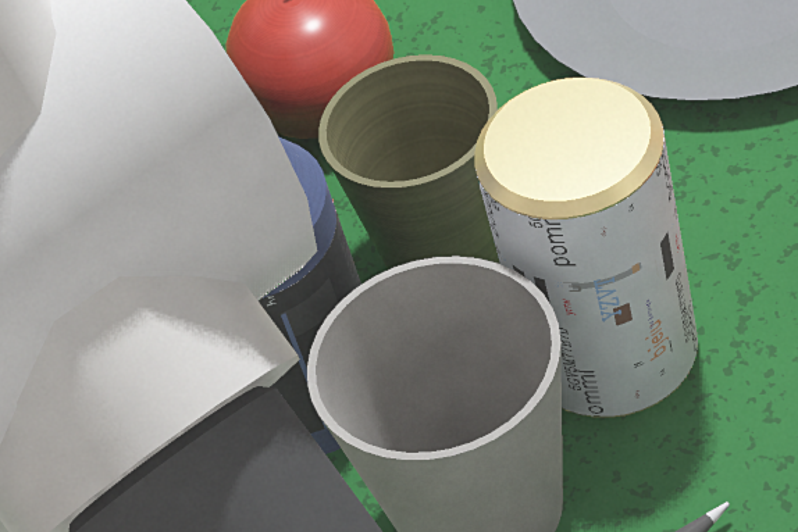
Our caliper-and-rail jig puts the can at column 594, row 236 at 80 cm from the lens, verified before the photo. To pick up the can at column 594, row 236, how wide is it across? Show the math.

Distance: about 80.0 cm (your figure)
Edge pixels: (501, 262), (679, 233)
Span in pixels = sqrt((679 - 501)^2 + (262 - 233)^2) = 180 px
Focal length: about 2270 px
True span = distance * span in pixels / focal length = 80.0 * 180 / 2270 = 6.3 cm
